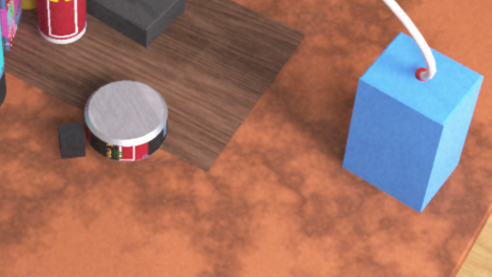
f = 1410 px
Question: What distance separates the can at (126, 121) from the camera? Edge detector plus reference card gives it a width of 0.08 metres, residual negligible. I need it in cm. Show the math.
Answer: Real size ≈ 8.0 cm (from the question)
Edges: (84, 120), (167, 120)
Size in the image = 167 − 84 = 83 px
Depth = focal length × real size ÷ size in the image = 1410 × 8.0 ÷ 83 = 135.9 cm
